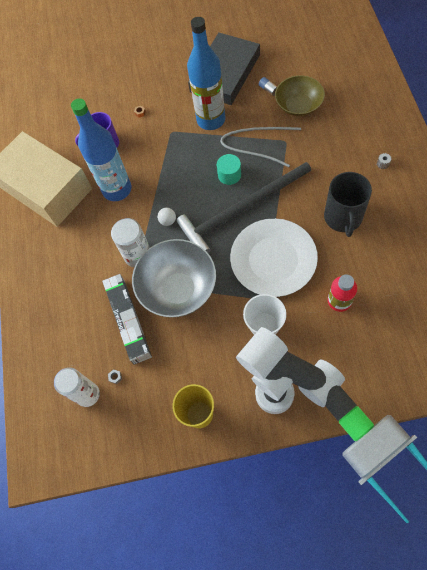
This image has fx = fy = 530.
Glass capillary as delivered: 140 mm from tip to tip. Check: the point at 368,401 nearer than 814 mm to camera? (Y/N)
N
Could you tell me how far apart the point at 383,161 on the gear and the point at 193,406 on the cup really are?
about 725 mm
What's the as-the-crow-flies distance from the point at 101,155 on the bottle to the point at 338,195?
about 547 mm
